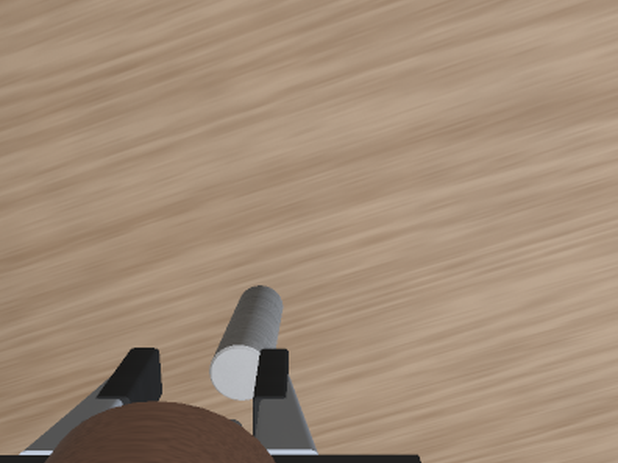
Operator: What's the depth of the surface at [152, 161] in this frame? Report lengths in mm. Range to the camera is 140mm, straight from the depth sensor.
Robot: 140
